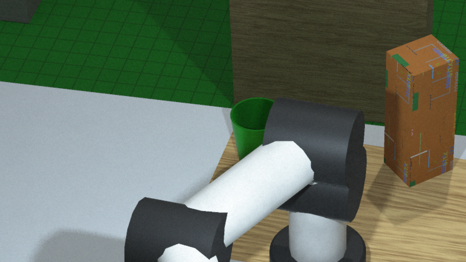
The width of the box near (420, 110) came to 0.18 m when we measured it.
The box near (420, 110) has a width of 0.18 m.
